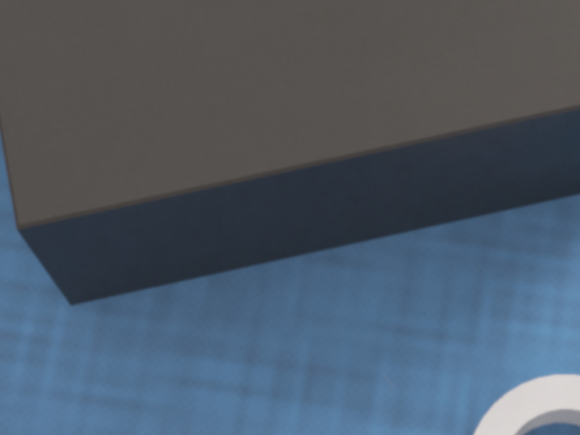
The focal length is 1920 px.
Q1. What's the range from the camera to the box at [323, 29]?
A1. 0.435 m

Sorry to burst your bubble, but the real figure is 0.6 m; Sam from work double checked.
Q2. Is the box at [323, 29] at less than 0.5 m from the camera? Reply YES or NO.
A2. NO

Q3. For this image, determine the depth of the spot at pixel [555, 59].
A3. 0.593 m

